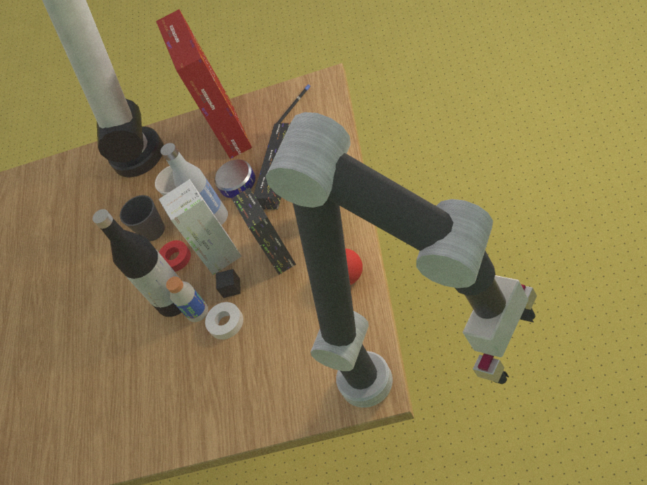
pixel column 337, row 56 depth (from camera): 3.011 m
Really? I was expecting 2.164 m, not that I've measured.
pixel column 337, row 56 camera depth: 3.011 m
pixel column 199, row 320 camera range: 1.712 m
